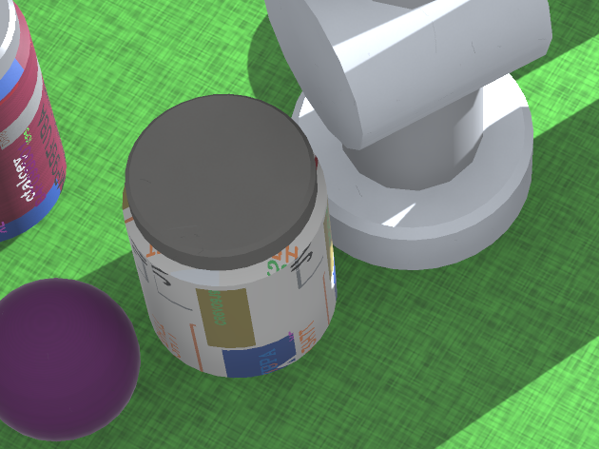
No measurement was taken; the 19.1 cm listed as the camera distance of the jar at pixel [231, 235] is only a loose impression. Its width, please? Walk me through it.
Distance from the camera ≈ 97.3 cm
Edges: (133, 255), (329, 216)
Size in pixels = √((329 − 133)² + (255 − 216)²) = 200 px
Focal length ≈ 2380 px
Actual size = distance from the camera × size in pixels ÷ focal length = 97.3 × 200 ÷ 2380 = 8.2 cm
